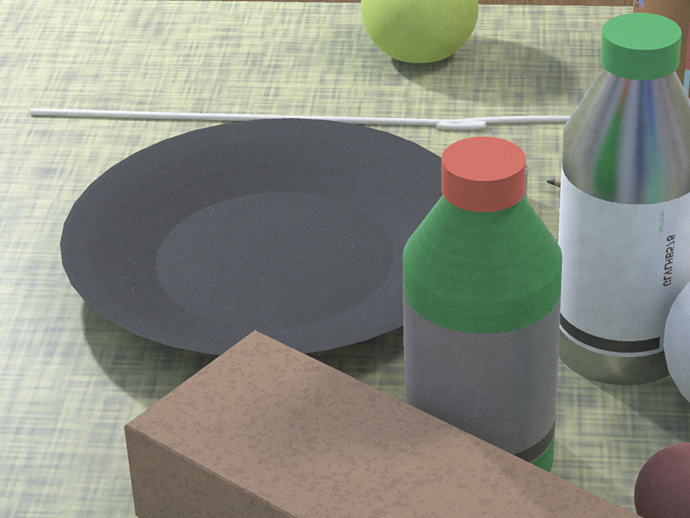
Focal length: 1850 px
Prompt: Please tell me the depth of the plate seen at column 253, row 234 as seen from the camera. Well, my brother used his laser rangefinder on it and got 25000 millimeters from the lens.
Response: About 862 millimeters, going by the photo. Is 25000 millimeters a typo?

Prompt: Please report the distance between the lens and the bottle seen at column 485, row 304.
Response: 658 millimeters

